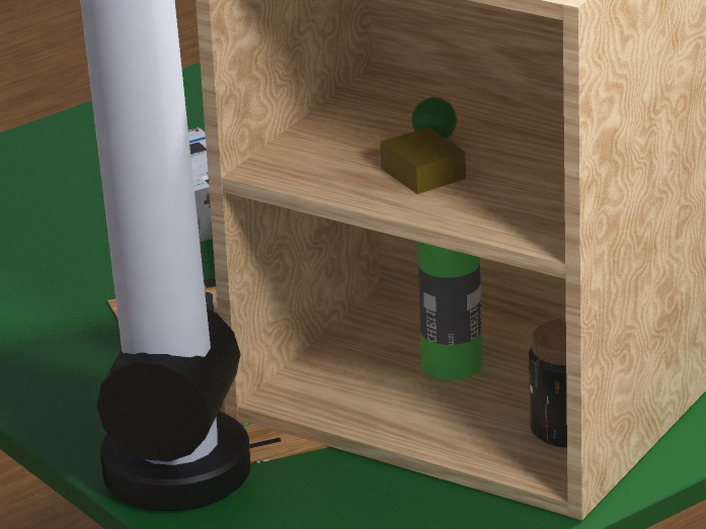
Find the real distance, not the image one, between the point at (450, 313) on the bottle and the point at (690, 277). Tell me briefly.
I get 0.24m.
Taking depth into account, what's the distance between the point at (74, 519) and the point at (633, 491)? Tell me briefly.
They're about 1.75m apart.
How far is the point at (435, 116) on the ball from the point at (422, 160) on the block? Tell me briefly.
They're about 0.08m apart.
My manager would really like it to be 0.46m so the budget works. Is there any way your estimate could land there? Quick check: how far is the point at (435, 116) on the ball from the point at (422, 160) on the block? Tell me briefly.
It's about 0.08m.
